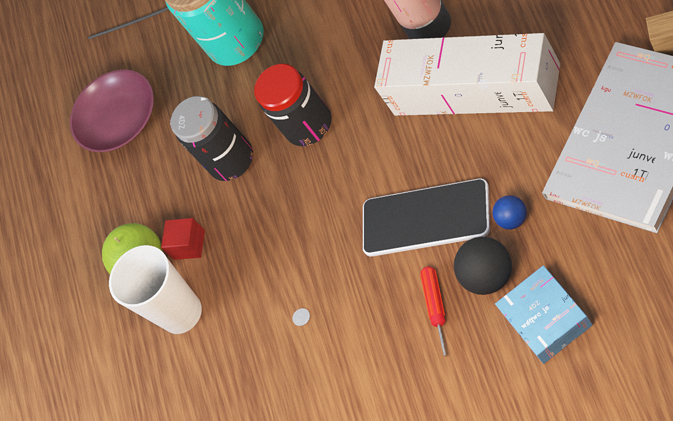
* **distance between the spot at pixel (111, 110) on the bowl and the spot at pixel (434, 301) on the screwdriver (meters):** 0.6
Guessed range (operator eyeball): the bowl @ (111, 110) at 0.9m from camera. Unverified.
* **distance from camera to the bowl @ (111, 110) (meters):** 2.3
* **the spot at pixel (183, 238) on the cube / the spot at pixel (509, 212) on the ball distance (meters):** 0.4
